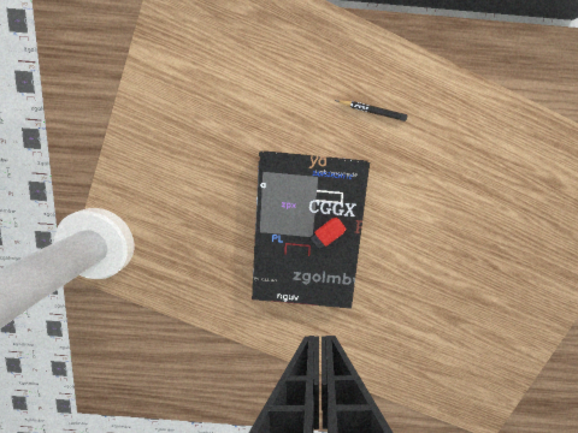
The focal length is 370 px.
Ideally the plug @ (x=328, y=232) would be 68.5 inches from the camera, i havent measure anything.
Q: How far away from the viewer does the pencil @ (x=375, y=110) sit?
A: It's roughly 16.3 inches from the lens.
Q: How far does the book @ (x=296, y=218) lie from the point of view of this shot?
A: About 17.3 inches from the camera.
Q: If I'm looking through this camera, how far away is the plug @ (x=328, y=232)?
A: About 16.9 inches.
